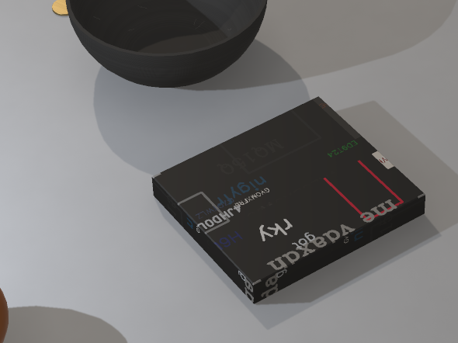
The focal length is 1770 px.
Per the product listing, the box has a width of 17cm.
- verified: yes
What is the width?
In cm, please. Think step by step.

True size = 17.0 cm (given)
There's nothing to calculate: the width is 17.0 cm.
